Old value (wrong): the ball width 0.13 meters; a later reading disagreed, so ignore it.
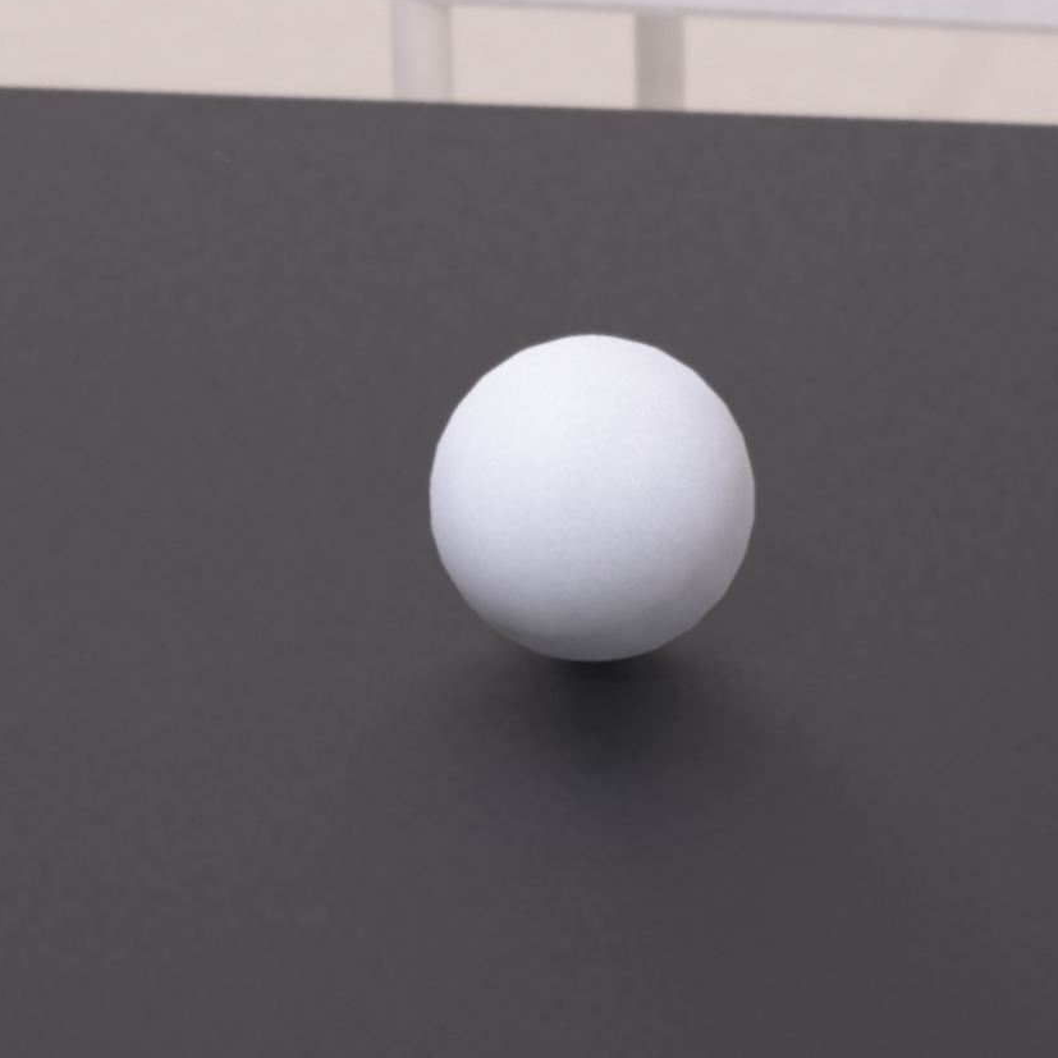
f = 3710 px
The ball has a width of 0.042 meters.
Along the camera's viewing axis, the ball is 0.467 meters out.
